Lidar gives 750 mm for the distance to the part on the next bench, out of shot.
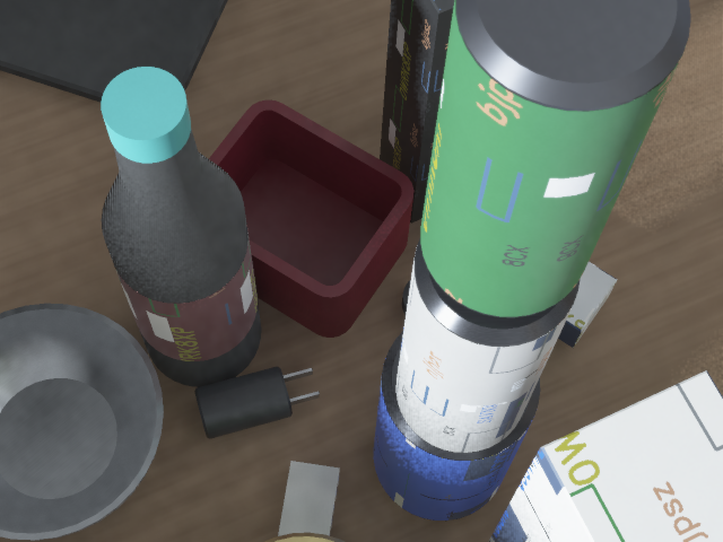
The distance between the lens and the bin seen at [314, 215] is 694 mm.
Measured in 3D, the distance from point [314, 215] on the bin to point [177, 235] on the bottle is 189 mm.
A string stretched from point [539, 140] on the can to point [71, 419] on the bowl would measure 409 mm.
